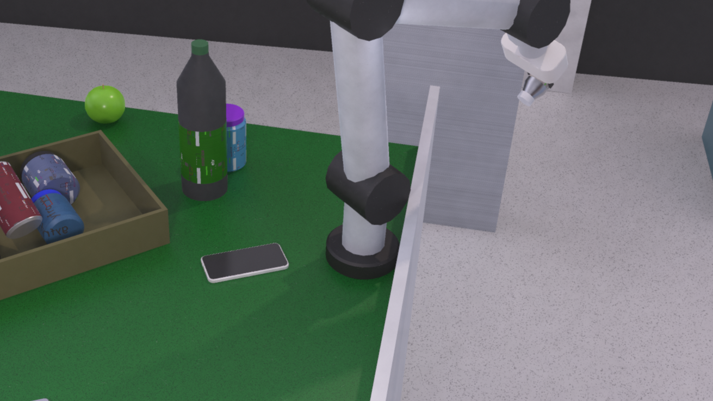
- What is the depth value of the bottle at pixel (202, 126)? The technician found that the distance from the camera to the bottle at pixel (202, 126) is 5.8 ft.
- From what you told me, 5.8 ft.
